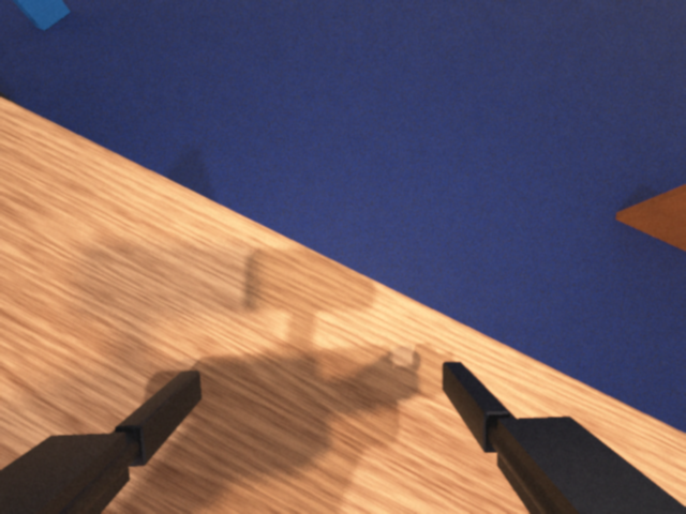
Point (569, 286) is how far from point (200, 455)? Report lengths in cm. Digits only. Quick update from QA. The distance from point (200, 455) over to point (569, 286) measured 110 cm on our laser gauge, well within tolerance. 110
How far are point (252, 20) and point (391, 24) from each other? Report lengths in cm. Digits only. 61.8
